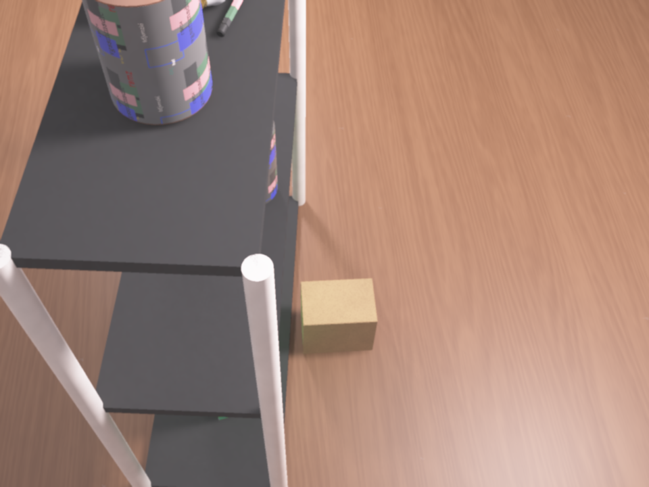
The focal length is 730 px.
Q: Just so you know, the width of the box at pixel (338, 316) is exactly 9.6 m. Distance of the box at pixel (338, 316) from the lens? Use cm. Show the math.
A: 9.6 m can't be right, so I'll go by the picture.
True size: about 9.6 cm
Edge pixels: (301, 317), (376, 314)
Size in the image = sqrt((376 - 301)^2 + (317 - 314)^2) = 75 px
Depth = focal length * true size / size in the image = 730 * 9.6 / 75 = 93.4 cm
